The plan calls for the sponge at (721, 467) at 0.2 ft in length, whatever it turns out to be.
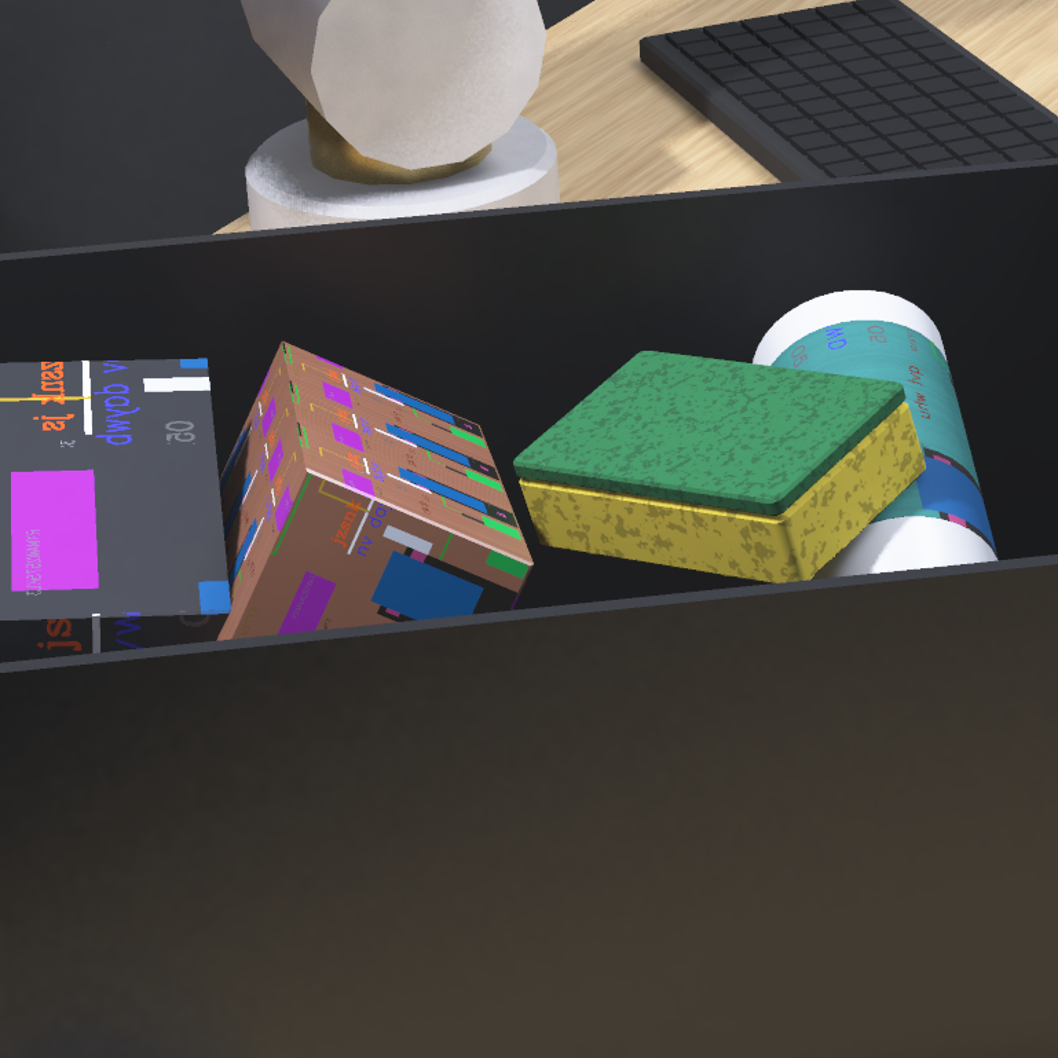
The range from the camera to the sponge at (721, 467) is 4.5 ft.
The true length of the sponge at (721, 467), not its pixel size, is 0.4 ft.
